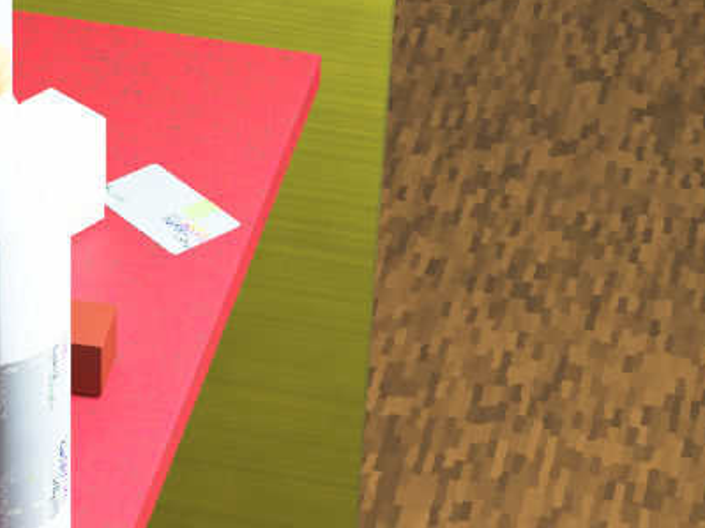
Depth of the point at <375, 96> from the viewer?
Approx. 8 feet.

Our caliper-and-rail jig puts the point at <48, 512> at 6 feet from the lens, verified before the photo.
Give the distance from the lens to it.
6 feet.

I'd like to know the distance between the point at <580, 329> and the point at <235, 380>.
Approx. 2.8 feet.

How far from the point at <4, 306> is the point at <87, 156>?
Approx. 1.3 feet.

